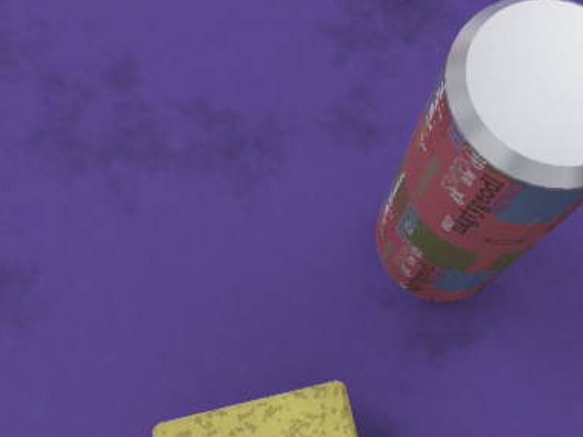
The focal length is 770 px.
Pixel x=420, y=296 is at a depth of 29.6 centimetres.
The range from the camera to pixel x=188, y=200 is 31.1 centimetres.
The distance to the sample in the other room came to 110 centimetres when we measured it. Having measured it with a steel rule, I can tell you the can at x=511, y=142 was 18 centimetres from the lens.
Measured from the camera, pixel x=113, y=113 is 32.8 centimetres away.
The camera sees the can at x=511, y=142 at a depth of 18 centimetres.
